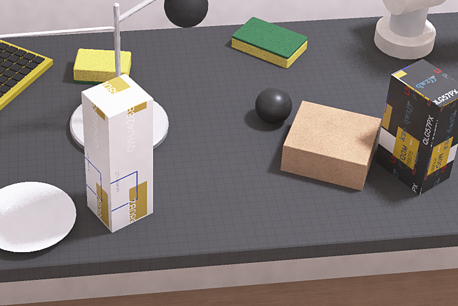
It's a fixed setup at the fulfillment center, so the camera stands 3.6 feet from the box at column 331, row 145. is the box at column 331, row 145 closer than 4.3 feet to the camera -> yep
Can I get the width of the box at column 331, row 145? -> about 0.3 feet
